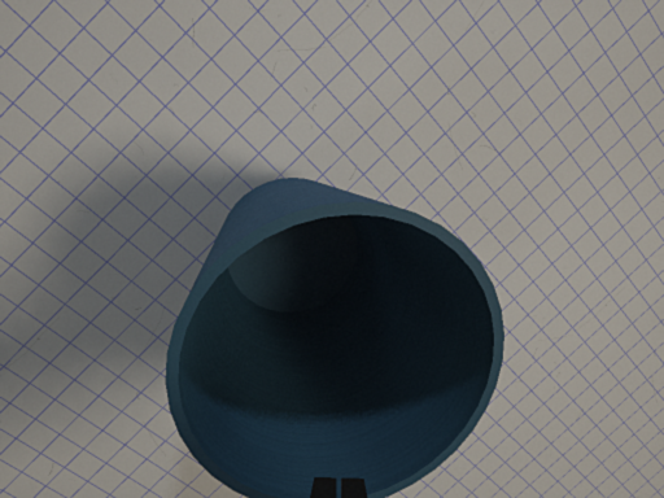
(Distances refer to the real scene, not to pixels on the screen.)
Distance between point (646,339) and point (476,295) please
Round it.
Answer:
approx. 20cm
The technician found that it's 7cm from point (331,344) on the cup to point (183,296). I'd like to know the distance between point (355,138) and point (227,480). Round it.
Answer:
approx. 15cm
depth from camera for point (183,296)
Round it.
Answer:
approx. 24cm
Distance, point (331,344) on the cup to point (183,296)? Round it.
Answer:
7cm
